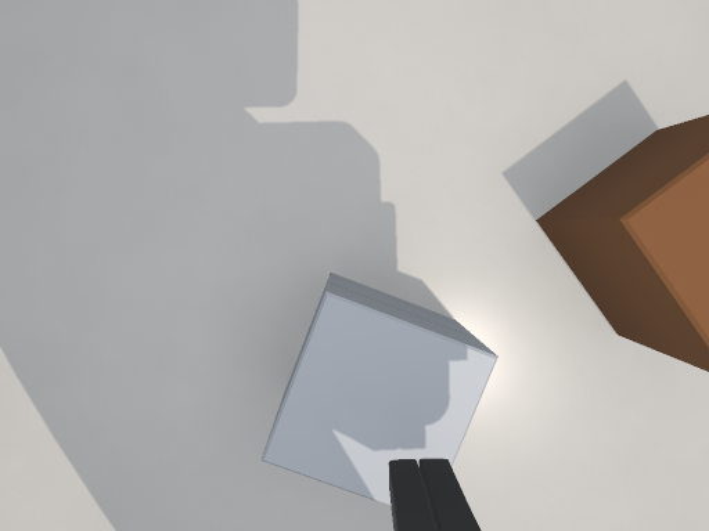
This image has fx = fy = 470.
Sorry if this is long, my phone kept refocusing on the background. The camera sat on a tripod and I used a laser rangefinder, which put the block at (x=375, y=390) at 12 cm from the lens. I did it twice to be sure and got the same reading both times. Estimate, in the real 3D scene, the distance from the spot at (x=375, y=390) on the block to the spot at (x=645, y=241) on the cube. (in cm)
Straight line: 7.6 cm.
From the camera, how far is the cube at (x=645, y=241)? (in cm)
That's 11.4 cm.
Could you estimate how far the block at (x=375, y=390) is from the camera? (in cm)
You said it's 12 cm.
